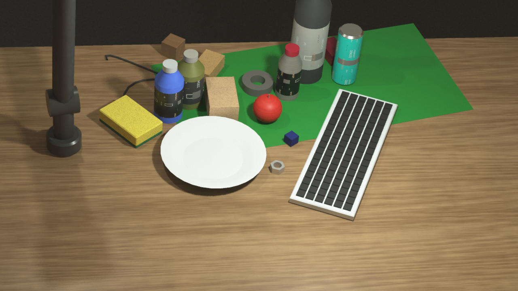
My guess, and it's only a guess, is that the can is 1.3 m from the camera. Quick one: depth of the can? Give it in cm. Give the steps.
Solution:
Physical span ≈ 5.2 cm
Edges: (335, 52), (359, 56)
Span in the image = sqrt((359 - 335)^2 + (56 - 52)^2) = 24 px
Focal length ≈ 1290 px
Distance = focal length * physical span / span in the image = 1290 * 5.2 / 24 = 279.5 cm
